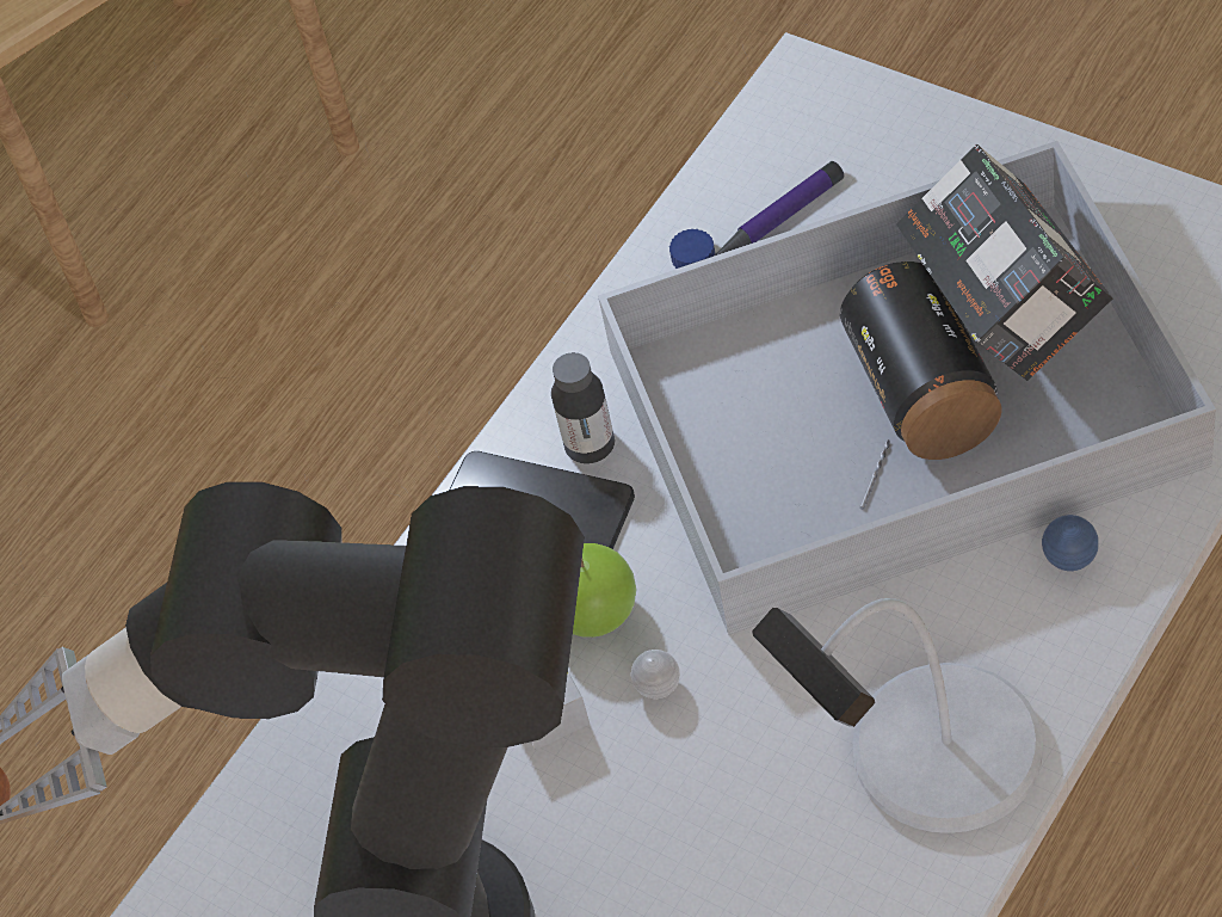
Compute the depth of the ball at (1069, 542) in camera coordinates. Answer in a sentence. That's 6.7 ft.
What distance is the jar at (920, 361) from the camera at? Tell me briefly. Close to 6.9 ft.
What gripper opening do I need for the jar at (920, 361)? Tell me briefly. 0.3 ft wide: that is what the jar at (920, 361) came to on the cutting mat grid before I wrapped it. 0.3 ft, going by the figure you gave.
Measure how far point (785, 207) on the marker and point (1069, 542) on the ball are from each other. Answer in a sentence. I get 1.5 ft.
